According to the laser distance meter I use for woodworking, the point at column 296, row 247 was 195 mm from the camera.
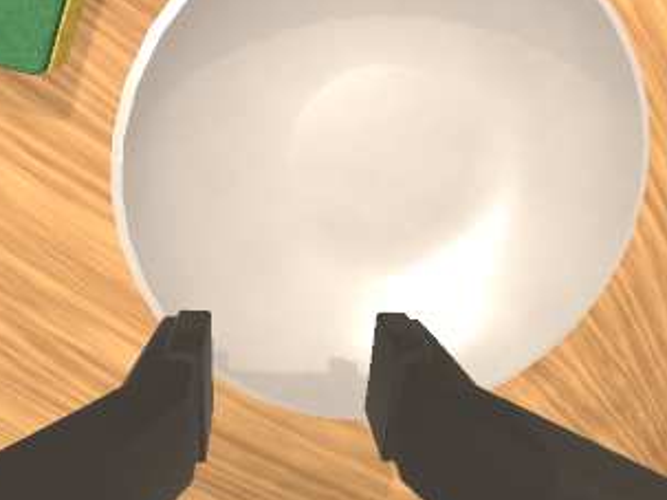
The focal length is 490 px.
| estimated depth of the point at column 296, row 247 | 195 mm |
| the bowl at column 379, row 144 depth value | 181 mm |
